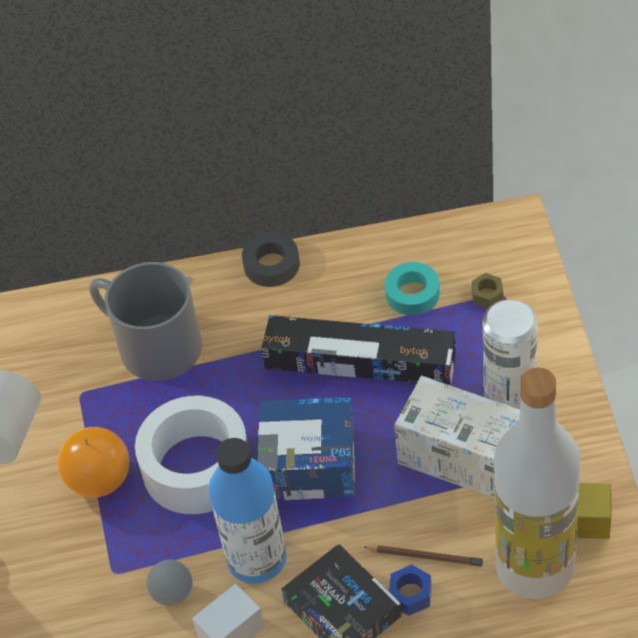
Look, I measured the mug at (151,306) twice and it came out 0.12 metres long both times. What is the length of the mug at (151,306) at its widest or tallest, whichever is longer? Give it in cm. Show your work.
Real size = 12.0 cm (given)
Answer: 12.0 cm
